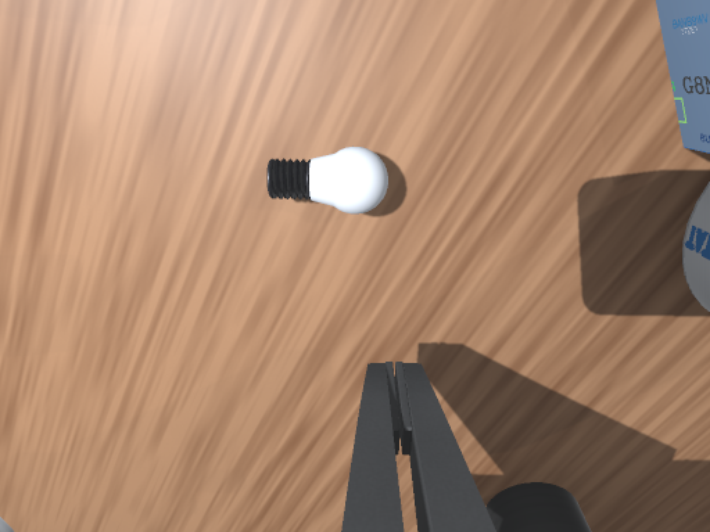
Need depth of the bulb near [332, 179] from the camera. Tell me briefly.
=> Approximately 11.5 cm.
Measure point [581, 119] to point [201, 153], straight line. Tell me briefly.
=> My estimate is 11.3 cm.
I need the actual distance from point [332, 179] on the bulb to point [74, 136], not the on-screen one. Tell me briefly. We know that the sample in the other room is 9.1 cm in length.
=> Roughly 8.3 cm in a straight line.
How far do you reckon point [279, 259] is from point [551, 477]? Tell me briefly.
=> 14.8 cm
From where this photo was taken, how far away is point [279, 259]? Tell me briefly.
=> Point [279, 259] sits about 14.4 cm away.
